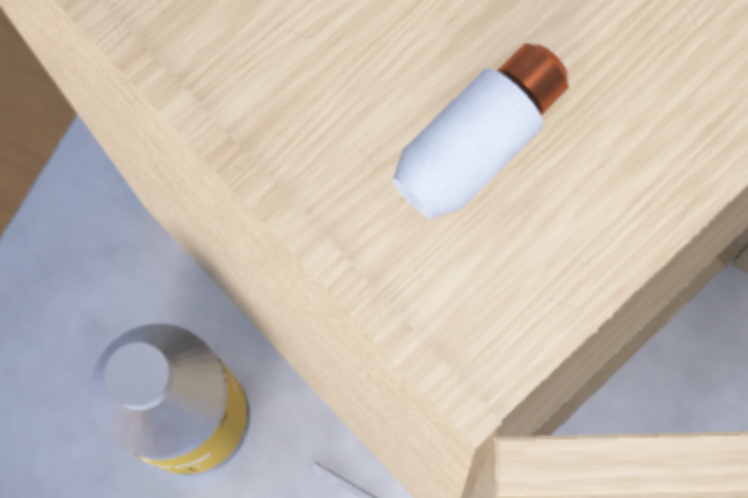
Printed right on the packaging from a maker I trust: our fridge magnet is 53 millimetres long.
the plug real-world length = 51 millimetres
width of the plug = 20 millimetres
